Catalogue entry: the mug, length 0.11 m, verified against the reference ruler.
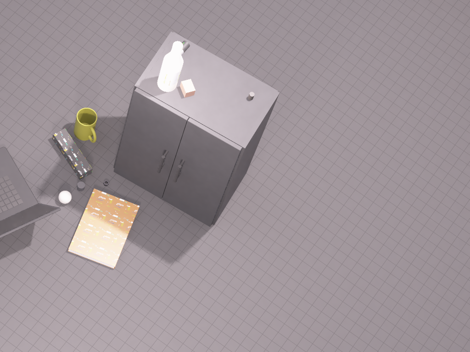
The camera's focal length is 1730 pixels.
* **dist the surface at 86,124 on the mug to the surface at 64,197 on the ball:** 0.29 m.
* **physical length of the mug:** 0.11 m.
